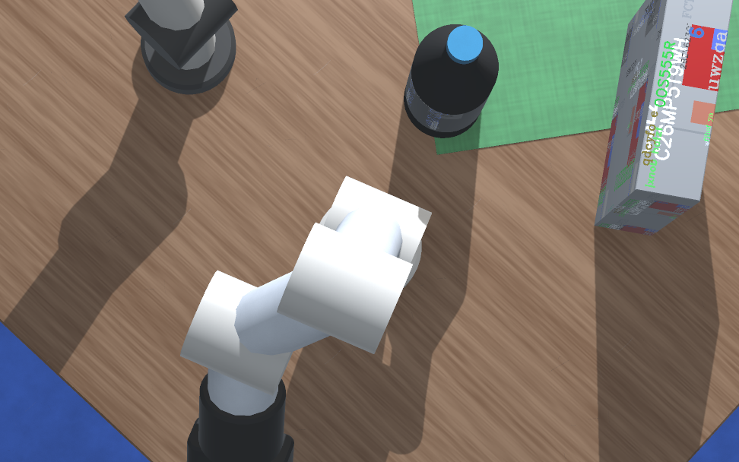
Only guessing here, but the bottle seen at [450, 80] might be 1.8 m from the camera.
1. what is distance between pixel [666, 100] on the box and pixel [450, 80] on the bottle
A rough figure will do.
0.2 m or so.
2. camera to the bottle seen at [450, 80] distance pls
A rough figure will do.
2.2 m from the camera.
